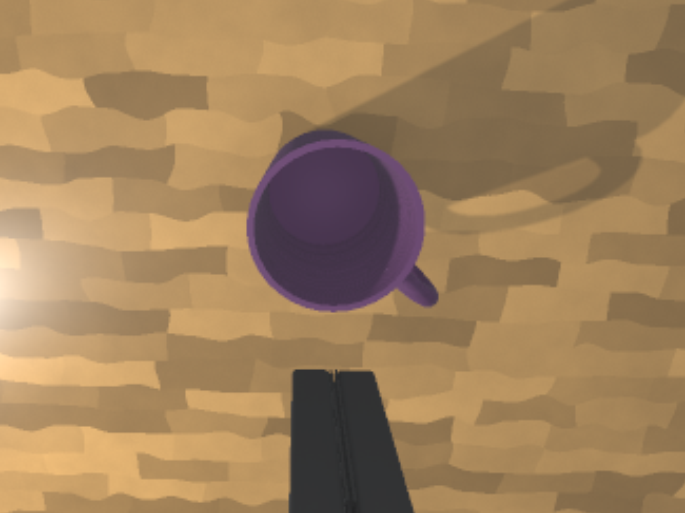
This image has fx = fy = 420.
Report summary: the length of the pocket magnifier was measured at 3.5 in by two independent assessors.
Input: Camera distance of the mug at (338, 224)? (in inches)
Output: 10.6 in
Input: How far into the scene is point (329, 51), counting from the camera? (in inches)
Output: 9.5 in
